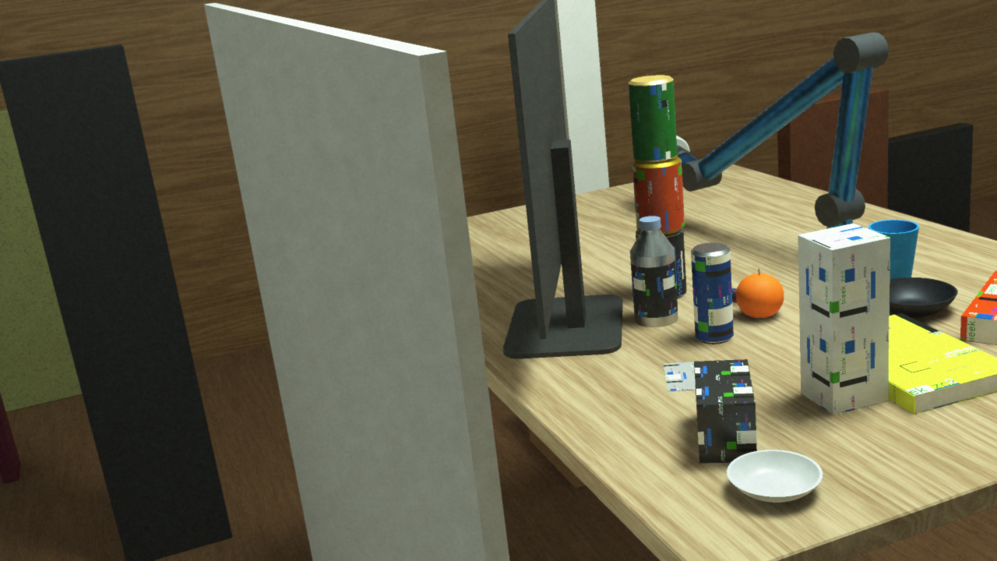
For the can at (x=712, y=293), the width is 0.05 meters.
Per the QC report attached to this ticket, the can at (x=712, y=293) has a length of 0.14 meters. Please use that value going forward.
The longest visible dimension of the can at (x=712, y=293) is 0.14 meters.
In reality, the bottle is 0.06 meters wide.
